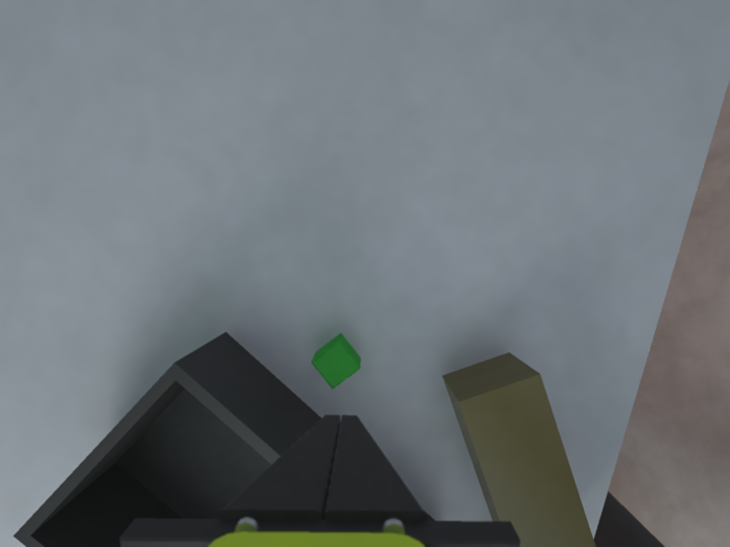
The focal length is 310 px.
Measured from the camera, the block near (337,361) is 0.216 meters away.
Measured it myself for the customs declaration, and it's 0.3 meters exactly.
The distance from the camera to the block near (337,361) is 0.3 meters.
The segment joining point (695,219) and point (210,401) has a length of 1.146 meters.
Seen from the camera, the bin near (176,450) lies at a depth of 0.337 meters.
